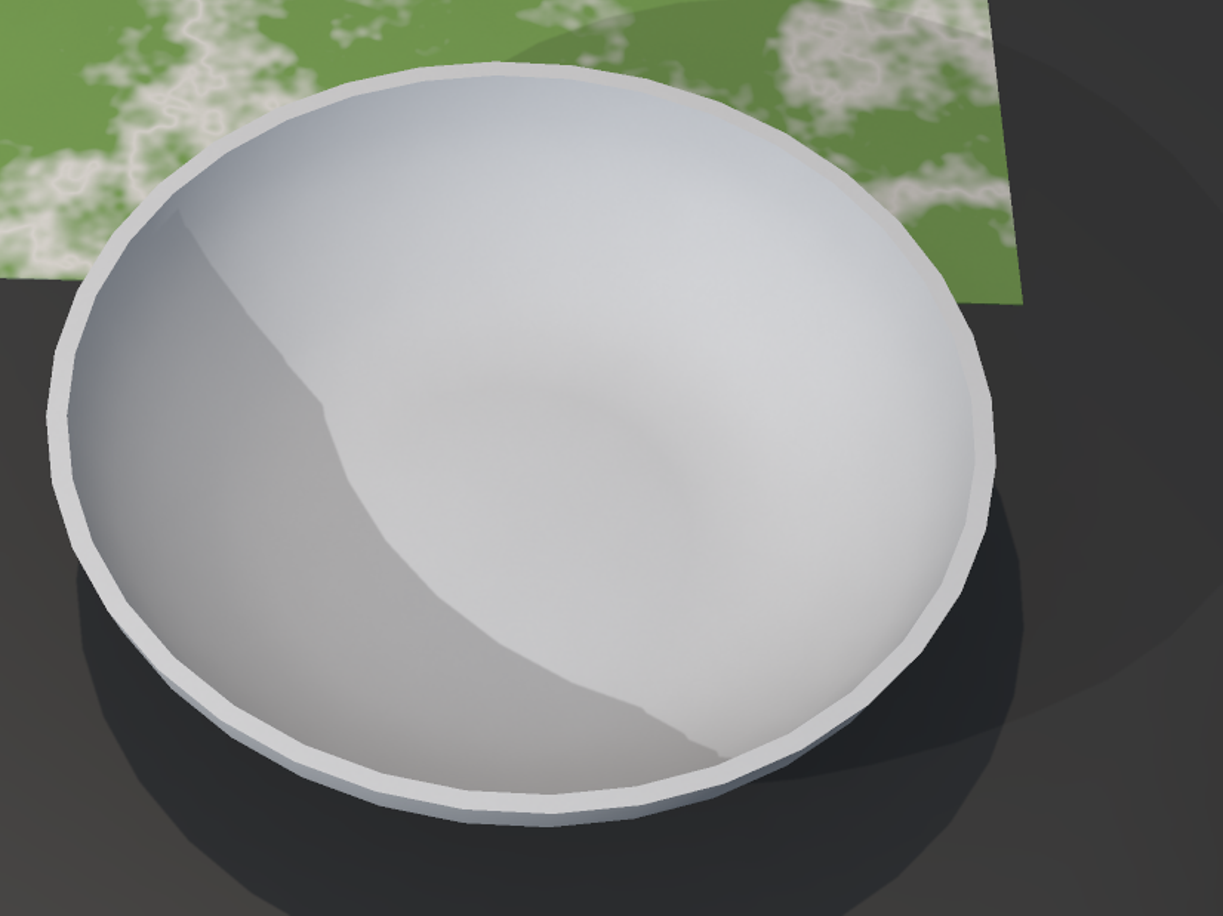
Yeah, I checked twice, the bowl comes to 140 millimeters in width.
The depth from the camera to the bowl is 576 millimeters.
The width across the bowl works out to 140 millimeters.
